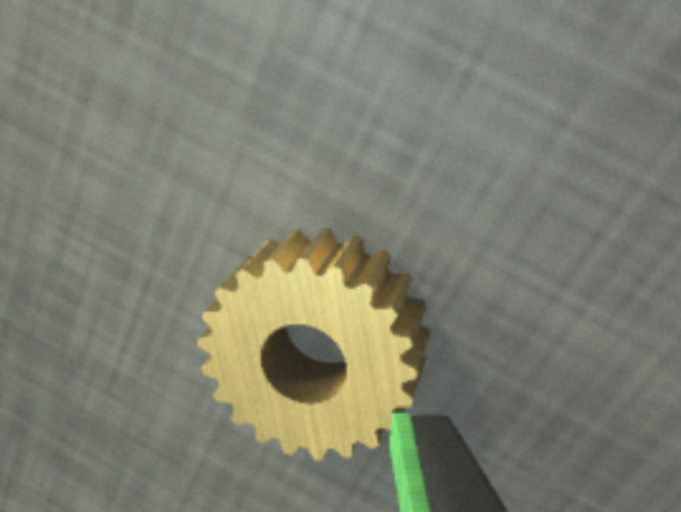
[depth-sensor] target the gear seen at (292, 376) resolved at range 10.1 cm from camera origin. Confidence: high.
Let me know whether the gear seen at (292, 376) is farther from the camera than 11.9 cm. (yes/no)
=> No
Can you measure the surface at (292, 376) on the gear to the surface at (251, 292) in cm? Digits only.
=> 1.5
